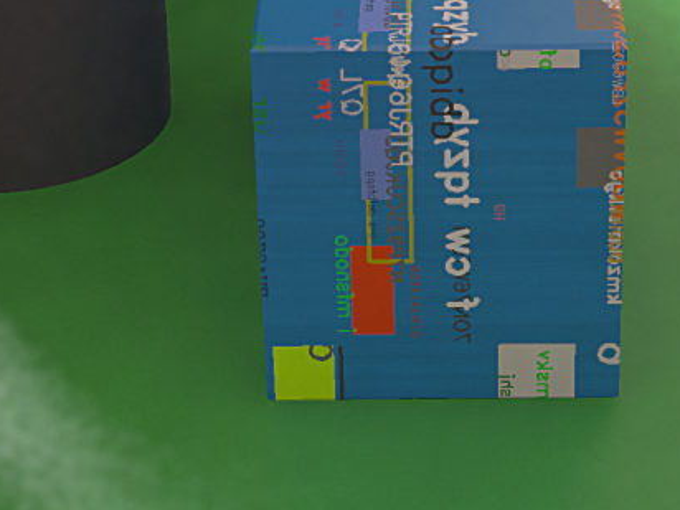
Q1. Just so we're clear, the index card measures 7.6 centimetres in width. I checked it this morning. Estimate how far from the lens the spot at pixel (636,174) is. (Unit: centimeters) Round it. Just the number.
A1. 57

